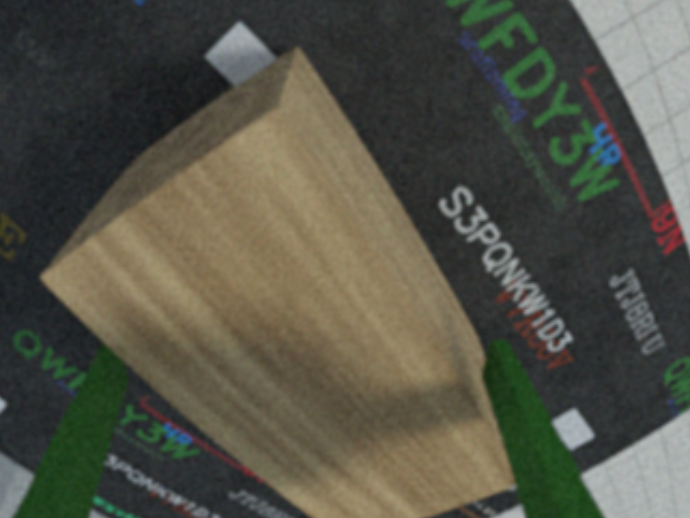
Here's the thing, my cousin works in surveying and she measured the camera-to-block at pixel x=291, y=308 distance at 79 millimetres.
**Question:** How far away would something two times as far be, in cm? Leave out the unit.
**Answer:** 15.8

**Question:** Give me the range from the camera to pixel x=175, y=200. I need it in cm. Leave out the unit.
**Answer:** 6.8

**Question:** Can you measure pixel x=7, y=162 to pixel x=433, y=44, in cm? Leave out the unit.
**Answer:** 11.6

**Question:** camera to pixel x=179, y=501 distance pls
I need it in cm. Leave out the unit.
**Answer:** 20.7

